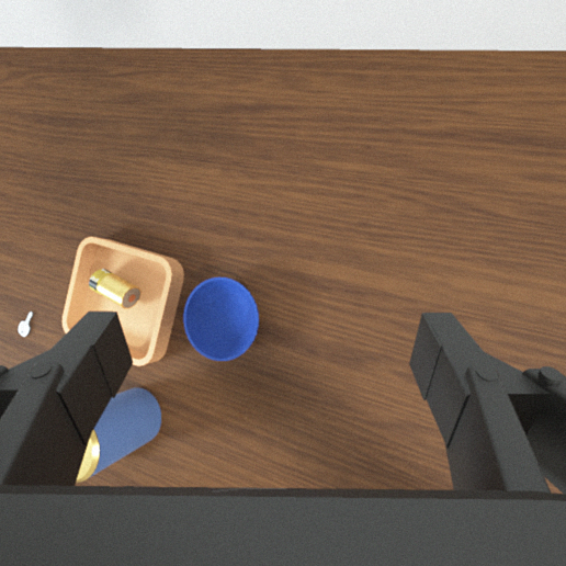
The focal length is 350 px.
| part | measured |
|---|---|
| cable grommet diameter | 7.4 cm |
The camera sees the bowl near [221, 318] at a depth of 44.3 cm.
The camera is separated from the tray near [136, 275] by 48.7 cm.
